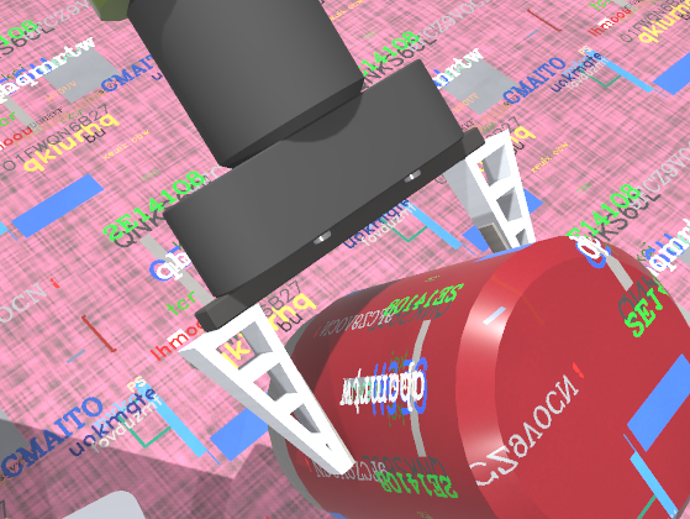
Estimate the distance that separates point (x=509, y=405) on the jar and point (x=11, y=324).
50.9 cm
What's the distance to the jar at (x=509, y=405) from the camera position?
20.9 cm
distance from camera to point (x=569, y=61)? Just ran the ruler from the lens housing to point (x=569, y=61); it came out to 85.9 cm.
85.9 cm
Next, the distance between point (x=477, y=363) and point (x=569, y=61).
68.6 cm
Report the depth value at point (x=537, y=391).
23 cm
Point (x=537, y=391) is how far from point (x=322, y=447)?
6.6 cm
